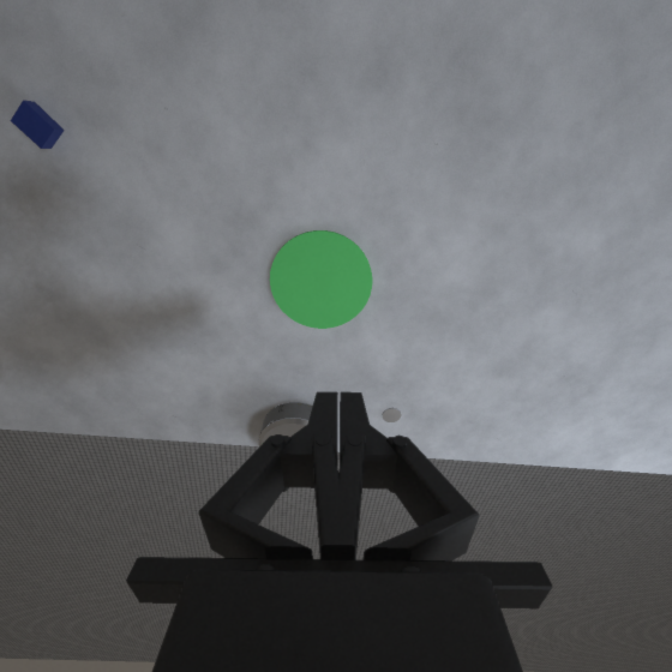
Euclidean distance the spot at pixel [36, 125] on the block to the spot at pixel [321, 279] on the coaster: 24.1 cm.
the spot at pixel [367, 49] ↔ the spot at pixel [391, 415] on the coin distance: 34.9 cm.
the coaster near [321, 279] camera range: 30.9 cm.
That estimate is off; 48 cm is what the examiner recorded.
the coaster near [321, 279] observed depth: 48 cm.
